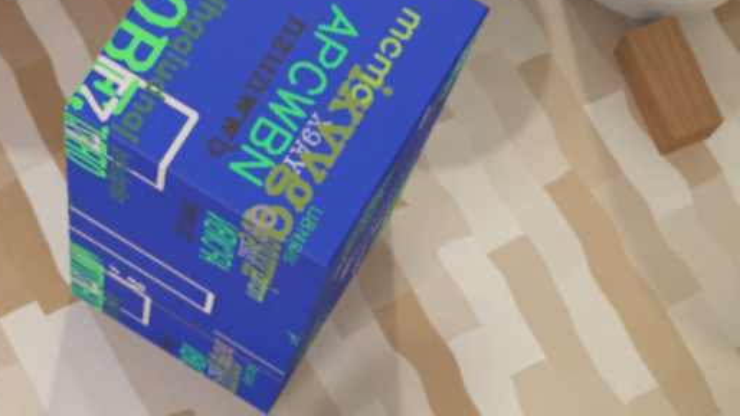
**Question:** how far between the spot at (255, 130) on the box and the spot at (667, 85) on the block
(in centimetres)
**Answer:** 23.2 centimeters.

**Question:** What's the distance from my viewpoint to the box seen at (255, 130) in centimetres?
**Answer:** 55.2 centimeters.

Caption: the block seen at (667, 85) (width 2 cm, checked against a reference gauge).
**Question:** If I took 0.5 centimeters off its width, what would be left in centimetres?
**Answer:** 1.5 centimeters.

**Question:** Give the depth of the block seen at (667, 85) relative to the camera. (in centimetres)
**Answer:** 69.6 centimeters.

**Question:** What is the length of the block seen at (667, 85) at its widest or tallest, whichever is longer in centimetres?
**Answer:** 3.6 centimeters.

